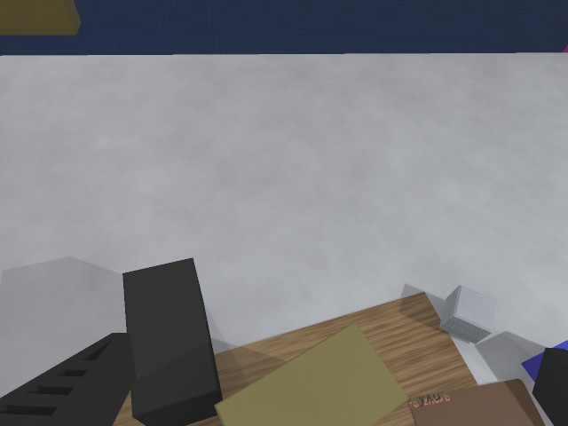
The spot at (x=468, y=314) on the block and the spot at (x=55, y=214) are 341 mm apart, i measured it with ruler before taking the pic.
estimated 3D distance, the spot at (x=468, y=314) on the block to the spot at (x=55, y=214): 341 mm.
